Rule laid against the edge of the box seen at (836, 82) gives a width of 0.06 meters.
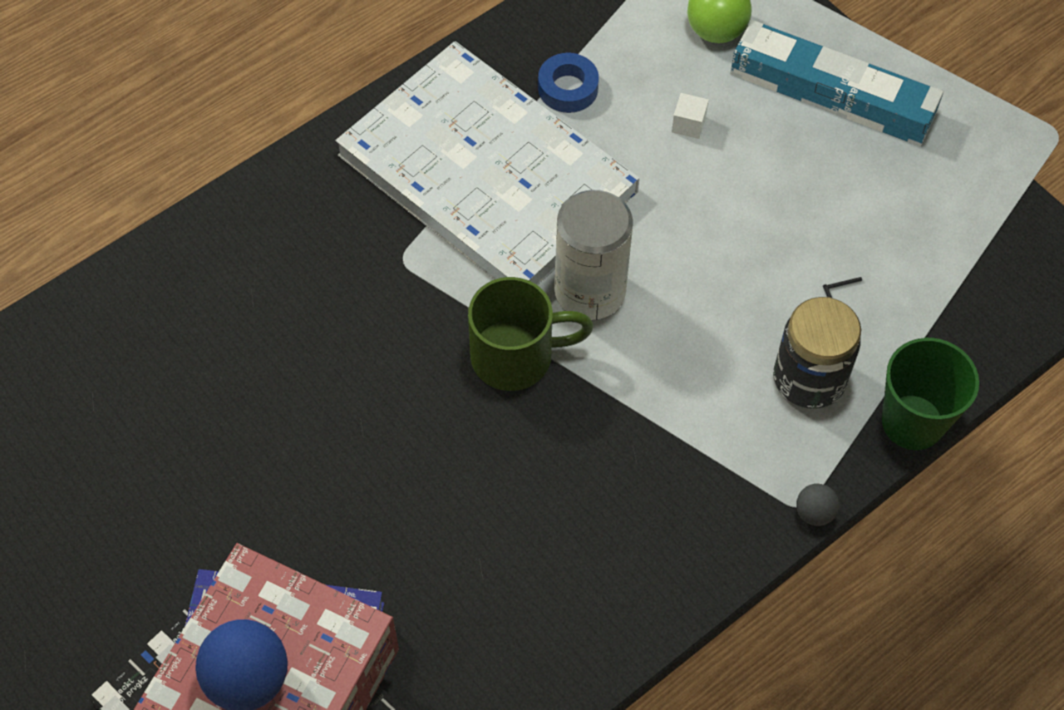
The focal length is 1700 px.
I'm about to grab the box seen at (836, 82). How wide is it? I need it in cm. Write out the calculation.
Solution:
Real span ≈ 6.0 cm, as given
Answer: 6.0 cm
